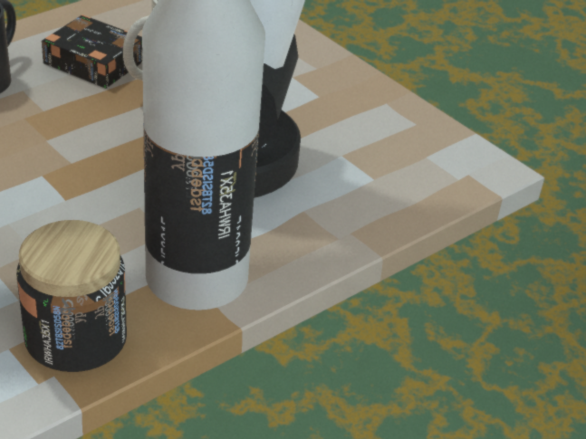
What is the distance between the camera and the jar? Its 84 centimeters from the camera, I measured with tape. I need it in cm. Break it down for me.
Distance = 84.0 cm (given)
No estimate is needed, so the answer is 84.0 cm.
